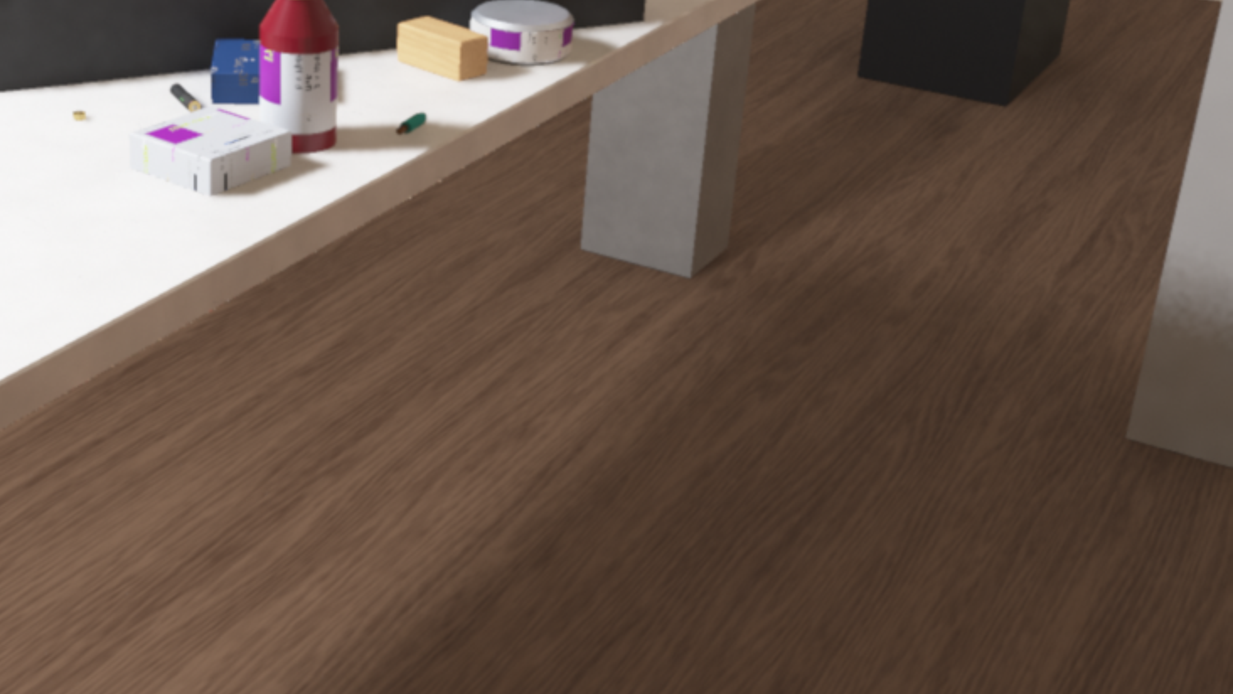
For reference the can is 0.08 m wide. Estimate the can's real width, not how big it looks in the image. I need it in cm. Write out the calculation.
True size = 8.0 cm (your figure)
No estimate is needed, so the answer is 8.0 cm.
